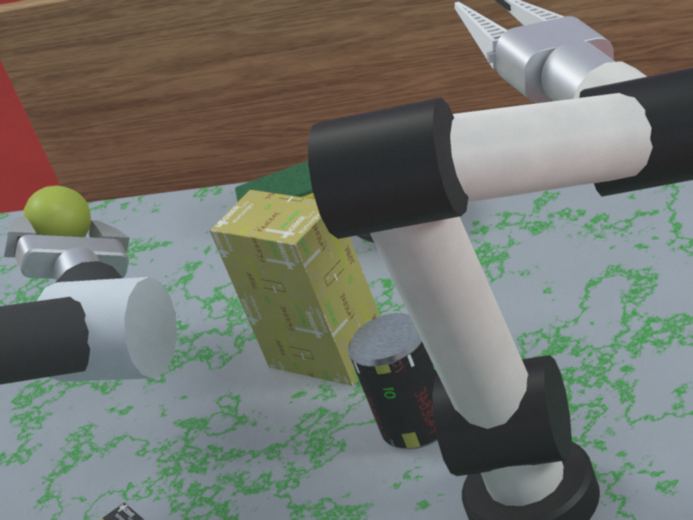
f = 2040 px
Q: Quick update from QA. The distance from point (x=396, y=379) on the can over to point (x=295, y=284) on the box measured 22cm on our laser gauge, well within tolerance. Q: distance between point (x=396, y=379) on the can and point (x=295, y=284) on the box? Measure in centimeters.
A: 22
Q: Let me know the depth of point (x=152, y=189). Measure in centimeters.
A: 357
